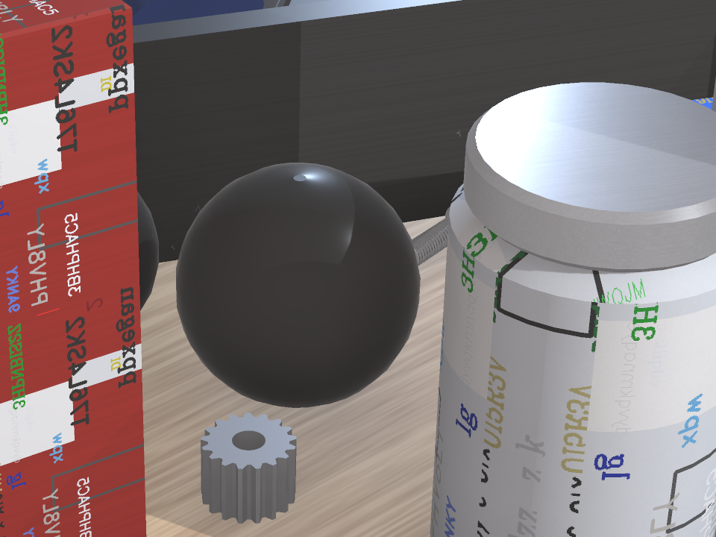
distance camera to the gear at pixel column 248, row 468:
54 centimetres
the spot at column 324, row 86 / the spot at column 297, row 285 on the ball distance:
11 centimetres
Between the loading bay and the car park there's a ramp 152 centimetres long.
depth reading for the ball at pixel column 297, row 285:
55 centimetres
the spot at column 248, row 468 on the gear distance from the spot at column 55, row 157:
13 centimetres
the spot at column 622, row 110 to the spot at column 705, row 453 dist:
8 centimetres
